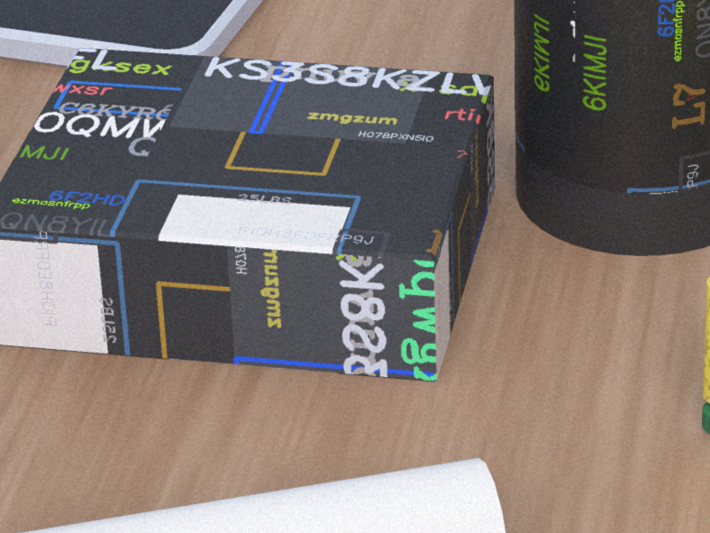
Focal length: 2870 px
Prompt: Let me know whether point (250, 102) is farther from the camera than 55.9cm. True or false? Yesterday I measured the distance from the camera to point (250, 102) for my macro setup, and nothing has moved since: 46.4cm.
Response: False.

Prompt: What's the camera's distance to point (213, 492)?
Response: That's 41.4cm.

